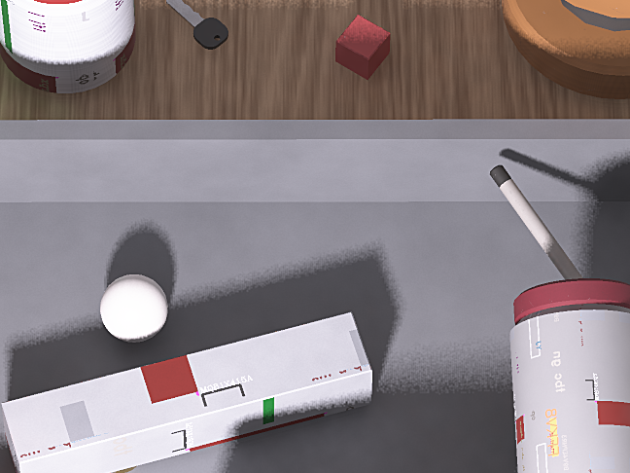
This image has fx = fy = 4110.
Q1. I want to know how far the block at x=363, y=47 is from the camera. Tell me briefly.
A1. The depth is 2.5 meters.

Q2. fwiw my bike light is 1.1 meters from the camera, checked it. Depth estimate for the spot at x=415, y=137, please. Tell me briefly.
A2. The depth is 2.41 meters.

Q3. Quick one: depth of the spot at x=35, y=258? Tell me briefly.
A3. Somewhere near 2.45 meters.

